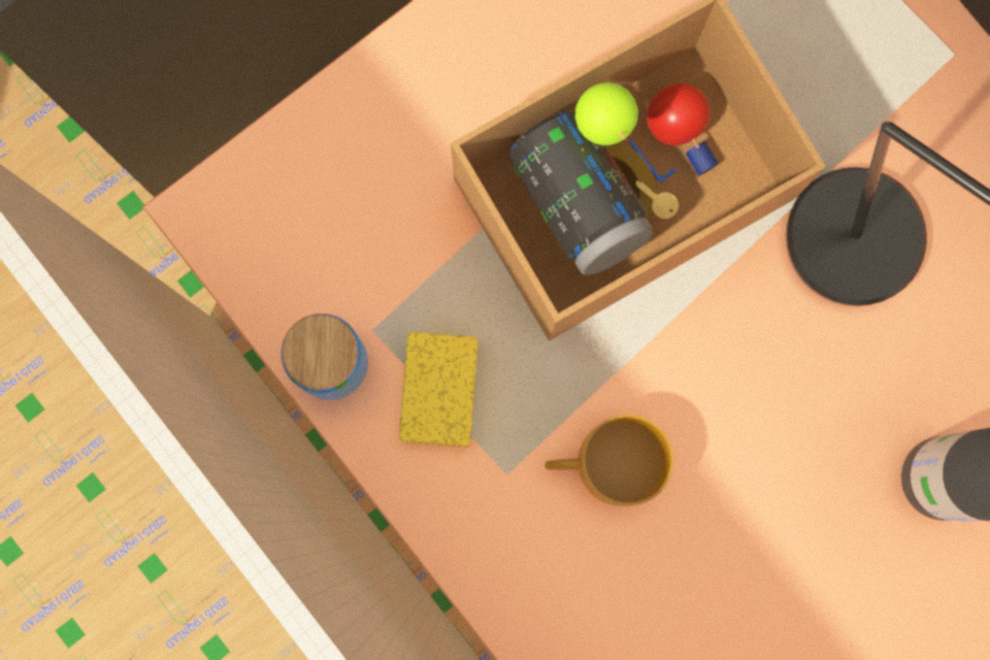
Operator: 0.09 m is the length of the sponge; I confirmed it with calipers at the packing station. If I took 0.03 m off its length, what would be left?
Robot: 0.06 m
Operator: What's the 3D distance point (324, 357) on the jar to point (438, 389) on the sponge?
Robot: About 0.11 m
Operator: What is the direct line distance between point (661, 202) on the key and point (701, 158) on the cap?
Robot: About 0.06 m
